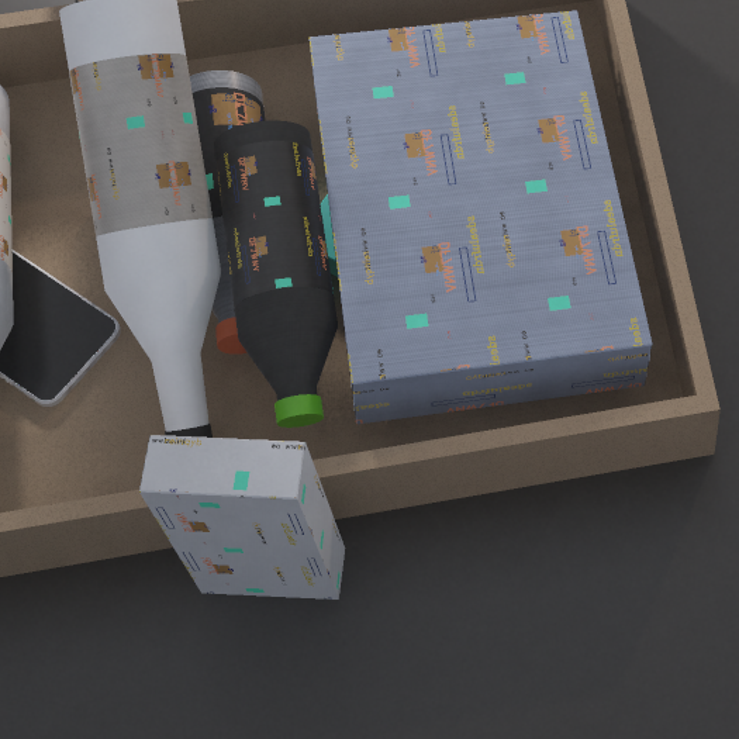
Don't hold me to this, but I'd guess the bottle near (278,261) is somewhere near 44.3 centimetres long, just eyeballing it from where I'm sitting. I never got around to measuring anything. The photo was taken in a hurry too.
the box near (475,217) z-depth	122.6 centimetres
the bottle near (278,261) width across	6.3 centimetres
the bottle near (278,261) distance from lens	117.7 centimetres
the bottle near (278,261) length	20.5 centimetres
